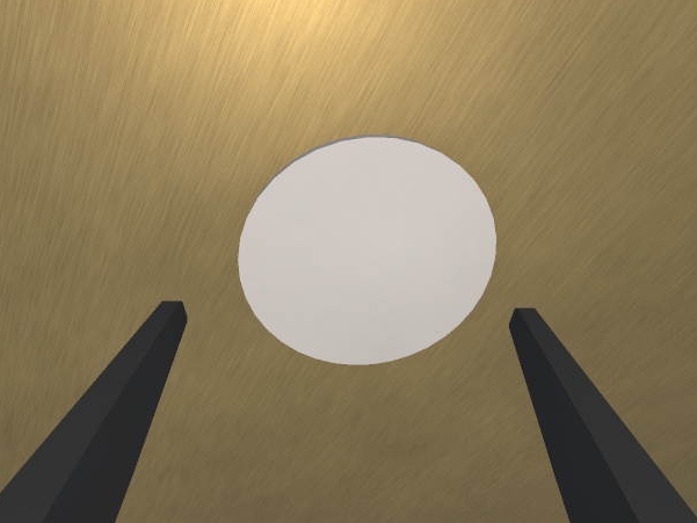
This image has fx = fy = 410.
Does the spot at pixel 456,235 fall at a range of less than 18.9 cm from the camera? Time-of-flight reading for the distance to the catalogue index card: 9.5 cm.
yes
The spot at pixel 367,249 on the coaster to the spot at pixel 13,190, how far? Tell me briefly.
About 11.3 cm apart.
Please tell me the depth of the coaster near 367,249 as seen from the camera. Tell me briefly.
Estimated at 14.3 cm.
